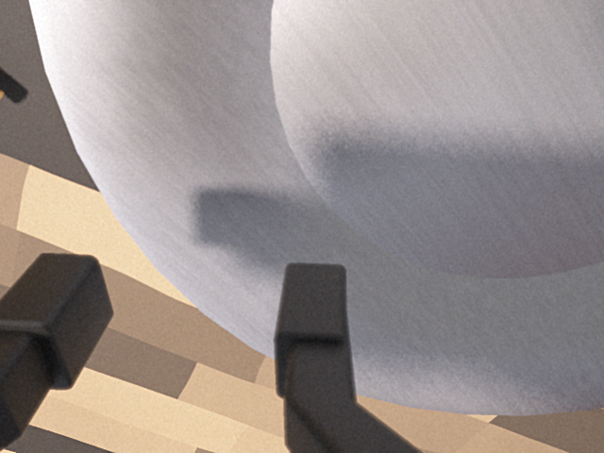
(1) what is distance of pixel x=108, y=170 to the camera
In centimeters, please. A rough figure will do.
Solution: Approximately 11cm.
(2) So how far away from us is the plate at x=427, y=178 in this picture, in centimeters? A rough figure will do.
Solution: Estimated at 12cm.
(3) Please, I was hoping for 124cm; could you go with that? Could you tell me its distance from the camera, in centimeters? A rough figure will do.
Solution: Maybe 12cm.
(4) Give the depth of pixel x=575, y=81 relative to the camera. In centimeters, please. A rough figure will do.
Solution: It's about 10cm away.
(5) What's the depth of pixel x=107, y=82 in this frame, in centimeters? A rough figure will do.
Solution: Estimated at 10cm.
